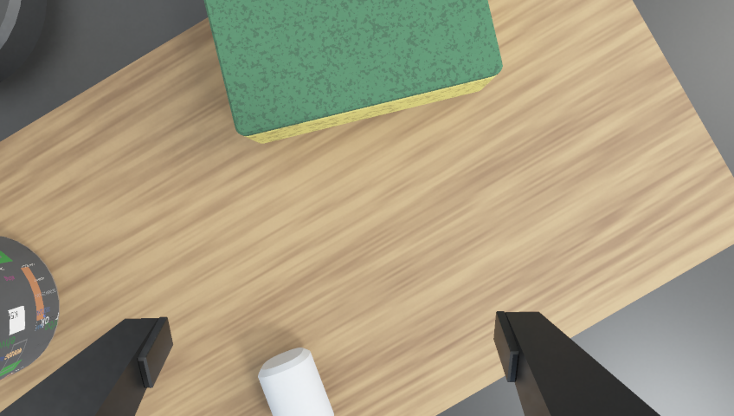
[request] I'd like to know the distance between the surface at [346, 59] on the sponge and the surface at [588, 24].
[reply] Approximately 0.119 m
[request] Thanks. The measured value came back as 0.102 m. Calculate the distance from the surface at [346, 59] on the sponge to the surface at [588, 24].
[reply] 0.102 m
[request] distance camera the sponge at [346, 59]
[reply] Approximately 0.189 m
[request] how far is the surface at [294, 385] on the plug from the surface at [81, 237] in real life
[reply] Approximately 0.105 m
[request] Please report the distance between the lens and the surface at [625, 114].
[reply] Approximately 0.222 m
